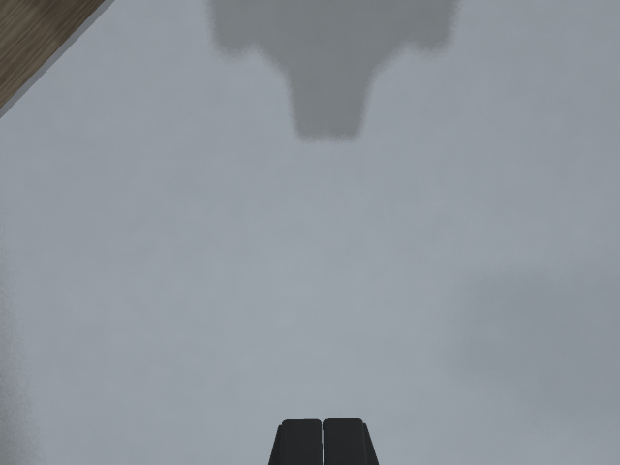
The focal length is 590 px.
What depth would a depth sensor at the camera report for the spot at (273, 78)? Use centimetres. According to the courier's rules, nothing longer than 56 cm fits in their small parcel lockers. 13.8cm
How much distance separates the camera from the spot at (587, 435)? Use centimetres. 17.3cm
